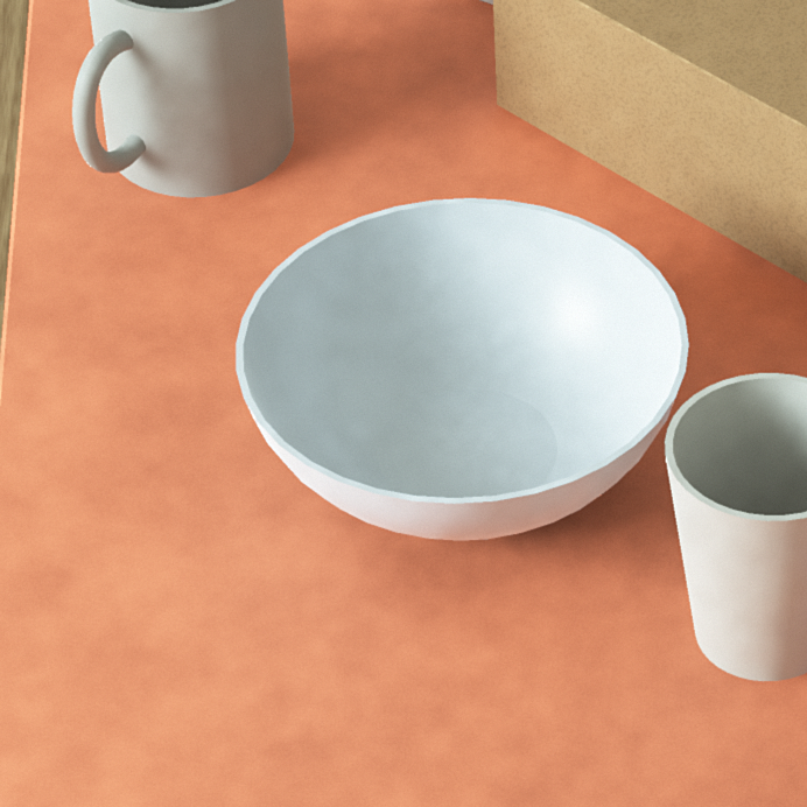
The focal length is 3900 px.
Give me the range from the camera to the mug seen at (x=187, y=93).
174 centimetres, roughly.
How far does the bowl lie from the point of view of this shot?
The camera is 169 centimetres from the bowl.
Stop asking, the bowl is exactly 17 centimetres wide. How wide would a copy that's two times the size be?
That comes to 34 centimetres.
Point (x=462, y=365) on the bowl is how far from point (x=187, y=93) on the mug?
I get 17 centimetres.
